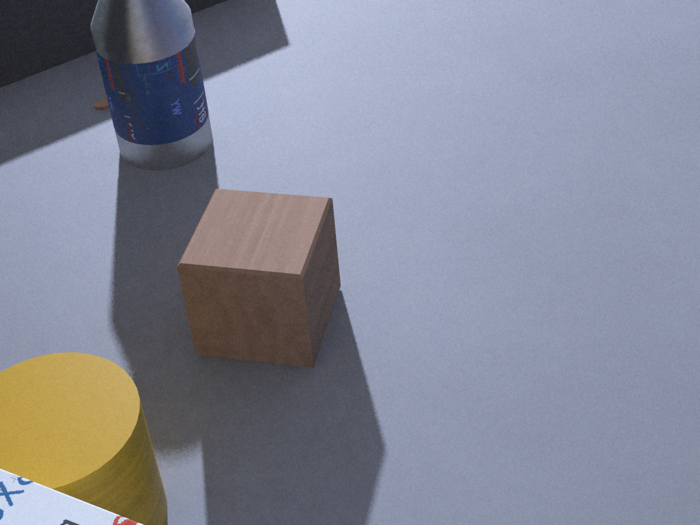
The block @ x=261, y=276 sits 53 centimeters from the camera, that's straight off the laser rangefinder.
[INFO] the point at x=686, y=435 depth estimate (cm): 52
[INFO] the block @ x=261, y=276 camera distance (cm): 53
